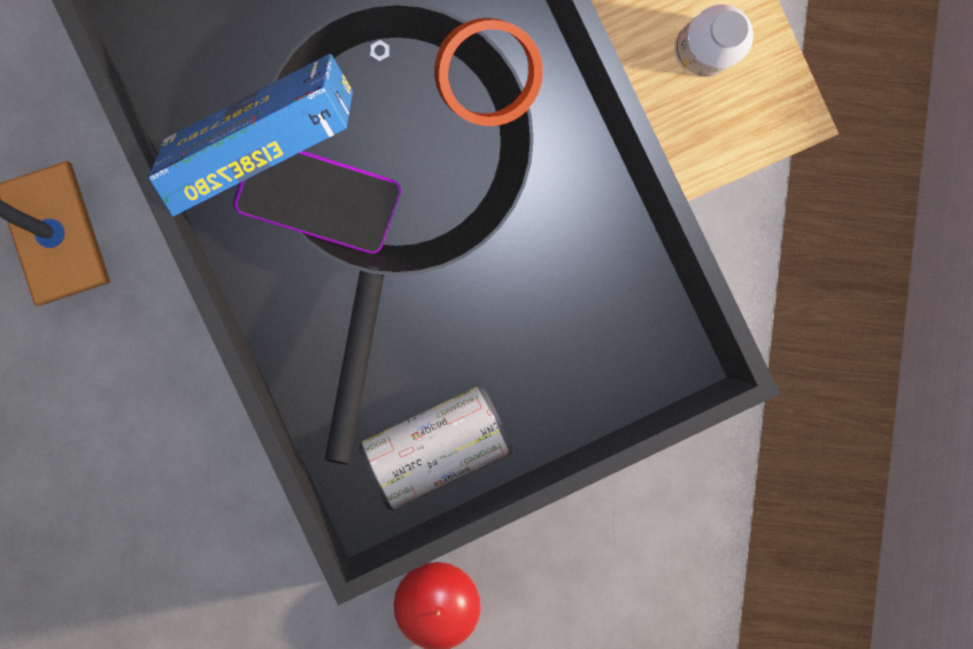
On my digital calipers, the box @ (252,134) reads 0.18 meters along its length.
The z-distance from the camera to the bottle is 1.86 meters.
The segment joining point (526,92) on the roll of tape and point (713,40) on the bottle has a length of 0.18 meters.
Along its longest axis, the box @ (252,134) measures 0.18 meters.
